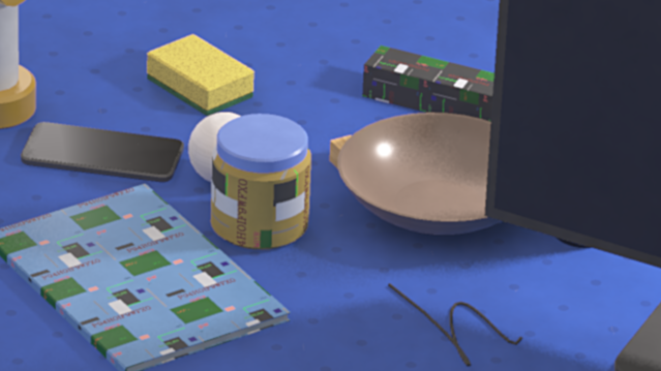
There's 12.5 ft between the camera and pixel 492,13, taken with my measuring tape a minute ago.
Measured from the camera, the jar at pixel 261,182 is 11.1 ft away.
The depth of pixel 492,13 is 12.5 ft.
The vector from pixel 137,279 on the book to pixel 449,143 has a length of 1.2 ft.
